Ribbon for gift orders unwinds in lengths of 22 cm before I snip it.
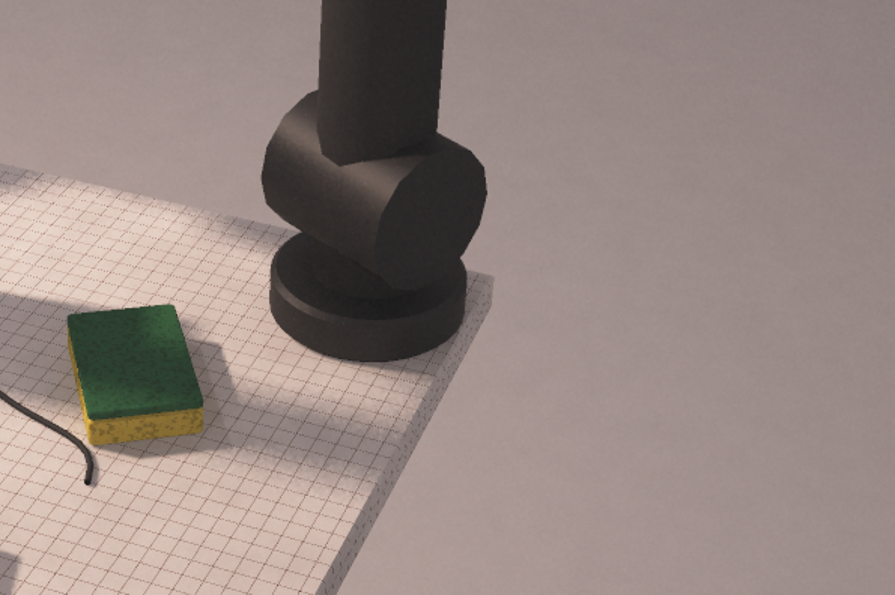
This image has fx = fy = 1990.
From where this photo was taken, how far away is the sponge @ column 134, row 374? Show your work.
Actual size ≈ 7.7 cm
Opposite edges: (75, 380), (193, 366)
Size in the image = sqrt((193 - 75)^2 + (380 - 366)^2) = 119 px
Distance from the camera = focal length * actual size / size in the image = 1990 * 7.7 / 119 = 128.8 cm
